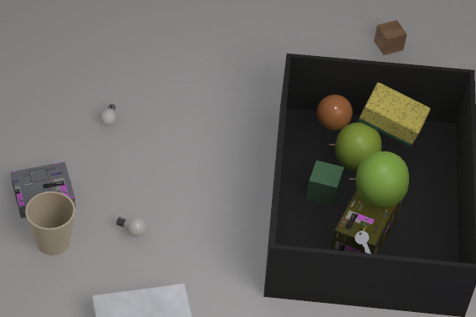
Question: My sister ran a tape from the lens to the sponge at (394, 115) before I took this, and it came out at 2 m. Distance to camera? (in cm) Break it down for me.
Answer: Distance ≈ 200.0 cm (your figure)
No estimate is needed, so the answer is 200.0 cm.
